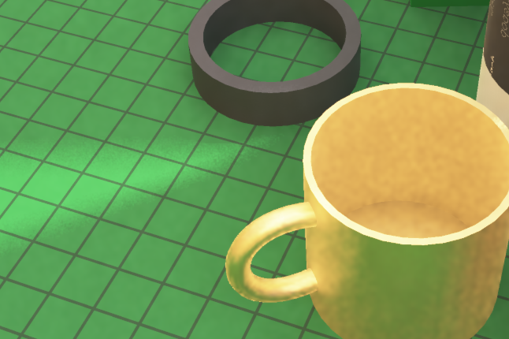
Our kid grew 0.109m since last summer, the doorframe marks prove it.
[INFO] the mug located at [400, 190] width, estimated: 0.09m.
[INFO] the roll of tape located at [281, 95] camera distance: 0.494m.
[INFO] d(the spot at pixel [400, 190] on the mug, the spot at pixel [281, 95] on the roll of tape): 0.079m.
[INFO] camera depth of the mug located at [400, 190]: 0.463m.
